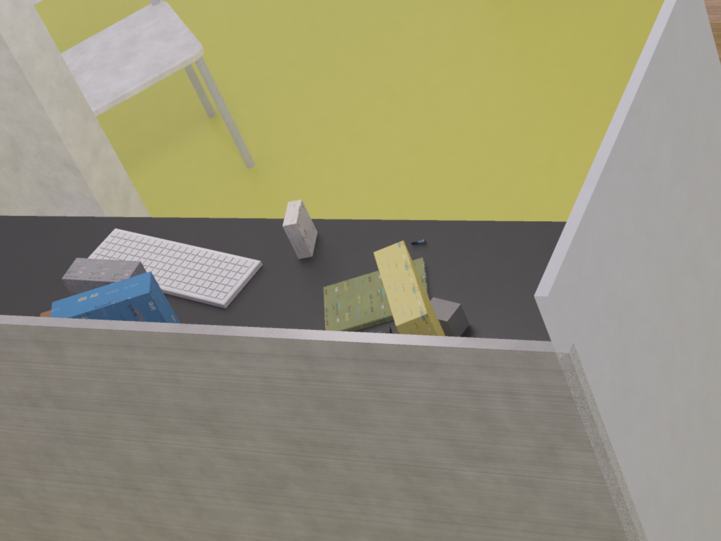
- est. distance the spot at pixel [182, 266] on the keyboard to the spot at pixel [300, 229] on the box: 1ft.
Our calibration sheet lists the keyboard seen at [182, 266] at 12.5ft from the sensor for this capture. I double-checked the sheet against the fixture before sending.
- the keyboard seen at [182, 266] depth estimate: 12.5ft.
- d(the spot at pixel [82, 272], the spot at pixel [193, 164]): 7.9ft.
